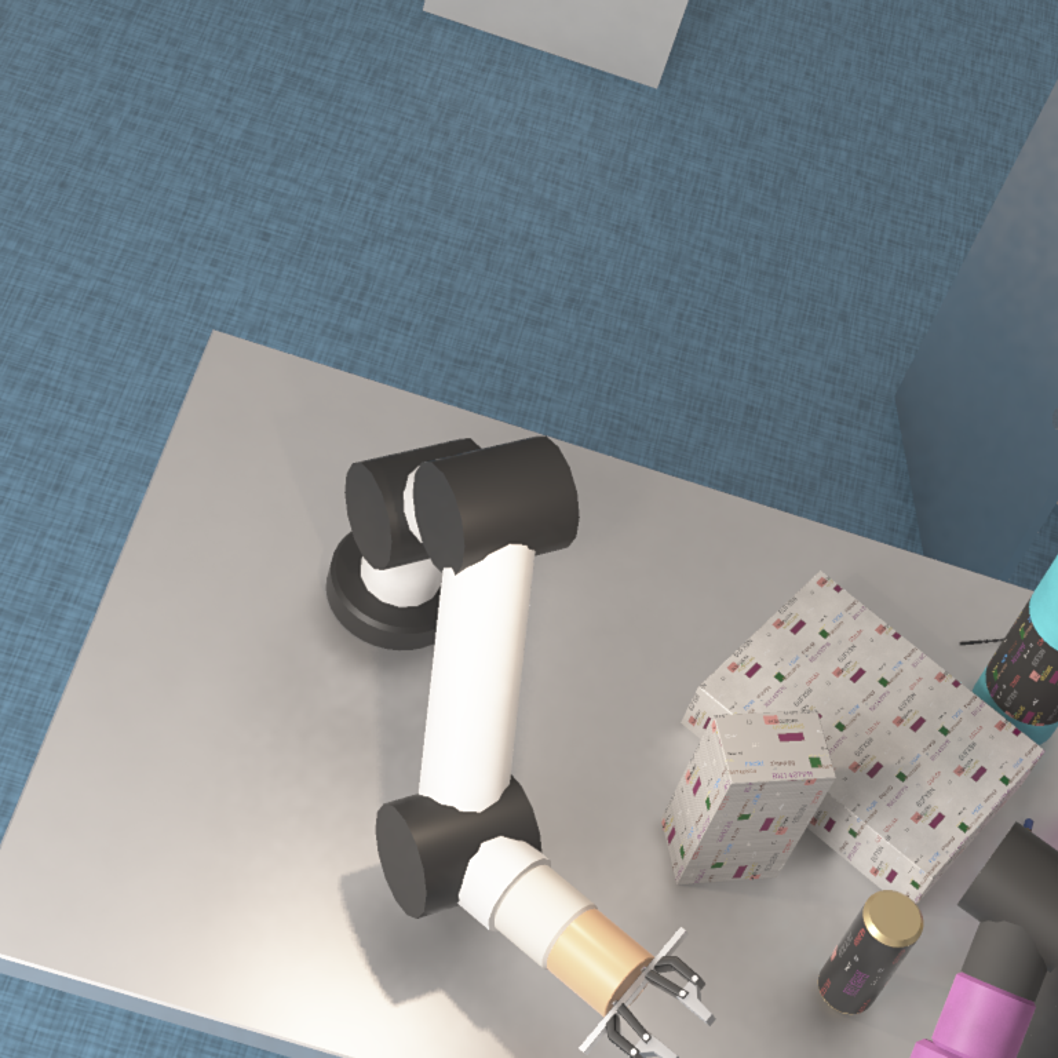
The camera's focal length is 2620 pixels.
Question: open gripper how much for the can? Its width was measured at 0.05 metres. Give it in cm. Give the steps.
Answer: Actual size ≈ 5.0 cm (as stated)
No estimate is needed, so the answer is 5.0 cm.
